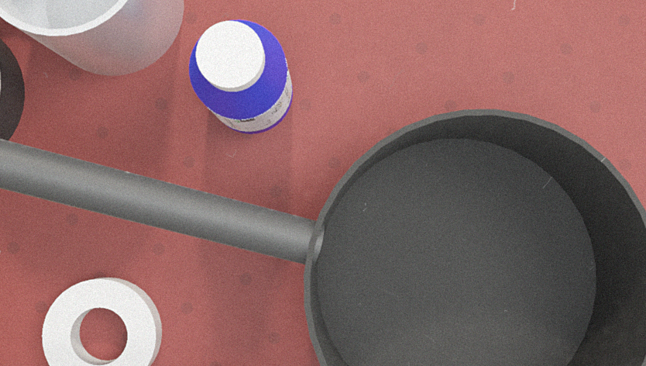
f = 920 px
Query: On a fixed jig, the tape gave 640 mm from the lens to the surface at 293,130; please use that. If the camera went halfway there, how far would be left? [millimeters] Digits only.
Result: 320
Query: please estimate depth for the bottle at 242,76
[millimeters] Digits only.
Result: 497
